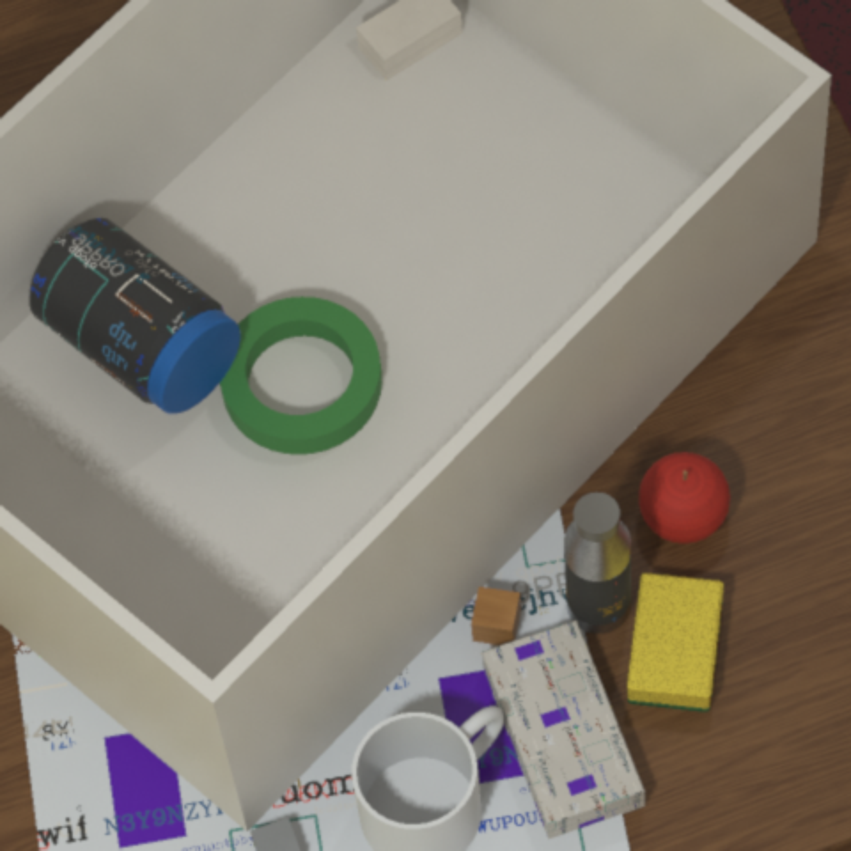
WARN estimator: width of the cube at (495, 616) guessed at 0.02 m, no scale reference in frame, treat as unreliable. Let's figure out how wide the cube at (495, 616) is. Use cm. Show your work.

Depth ≈ 243.9 cm
Opposite edges: (474, 613), (518, 620)
Span in pixels = √((518 − 474)² + (620 − 613)²) = 45 px
Focal length ≈ 3600 px
Real span = depth × span in pixels ÷ focal length = 243.9 × 45 ÷ 3600 = 3.0 cm
